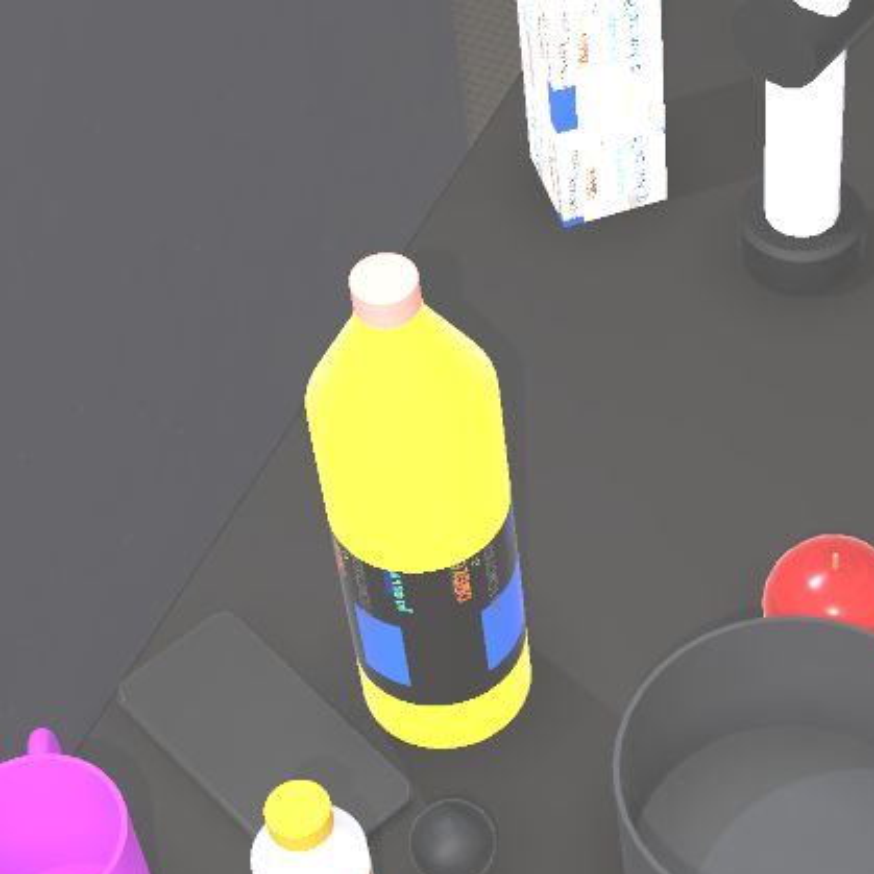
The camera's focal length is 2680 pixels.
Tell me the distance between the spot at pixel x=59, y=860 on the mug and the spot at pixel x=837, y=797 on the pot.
Around 1.3 ft.
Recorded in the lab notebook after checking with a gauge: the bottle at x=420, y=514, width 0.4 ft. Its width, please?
0.4 ft.
